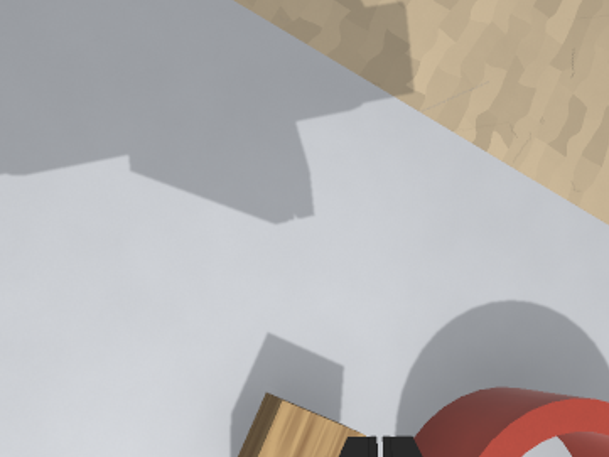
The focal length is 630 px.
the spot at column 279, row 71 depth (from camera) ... 24.1 centimeters.
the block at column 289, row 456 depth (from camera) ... 18.9 centimeters.
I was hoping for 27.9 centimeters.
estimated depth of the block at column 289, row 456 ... 18.9 centimeters.
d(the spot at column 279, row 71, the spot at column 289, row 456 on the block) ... 13.8 centimeters.
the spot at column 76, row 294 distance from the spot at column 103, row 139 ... 5.3 centimeters.
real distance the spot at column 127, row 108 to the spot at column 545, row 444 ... 20.4 centimeters.
